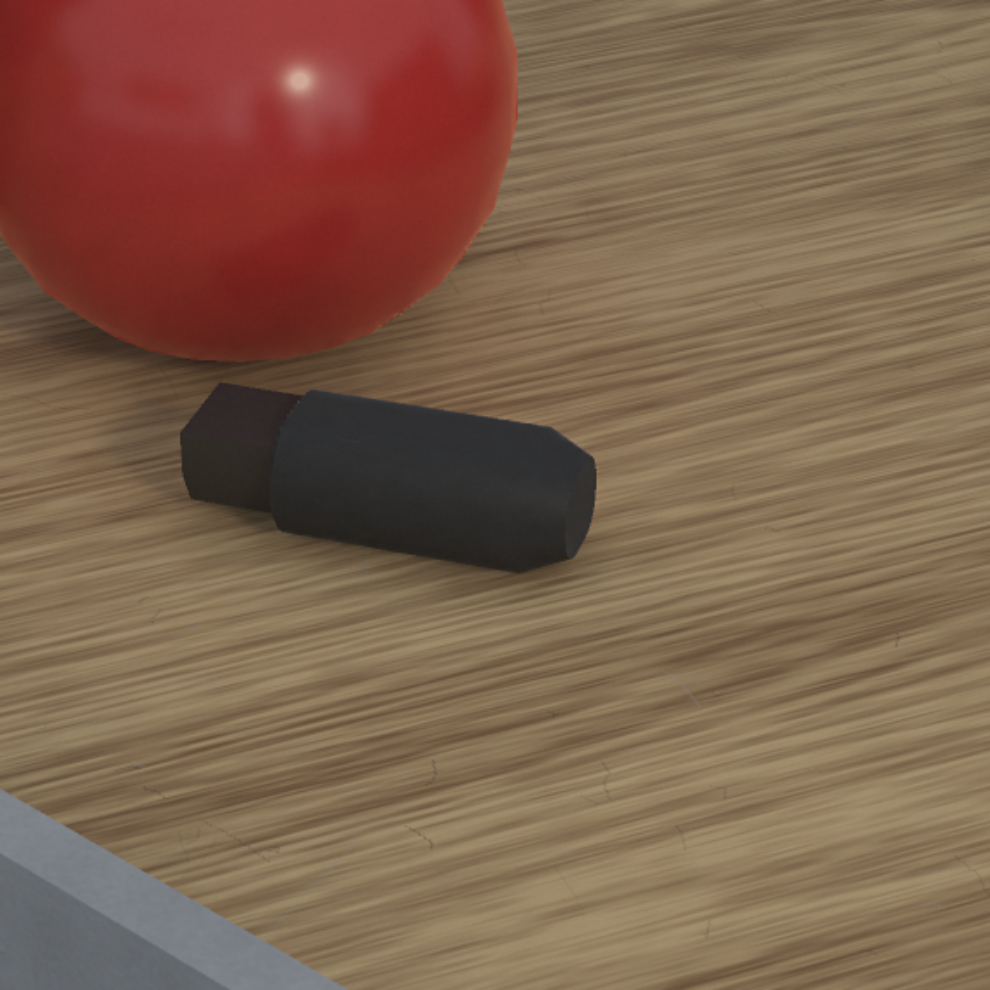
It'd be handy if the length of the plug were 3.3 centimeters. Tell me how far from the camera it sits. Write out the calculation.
True span ≈ 5.4 cm
Endpoints: (181, 443), (593, 509)
Span in pixels = √((593 − 181)² + (509 − 443)²) = 417 px
Focal length ≈ 3300 px
Distance = focal length × true span ÷ span in pixels = 3300 × 5.4 ÷ 417 = 42.7 cm
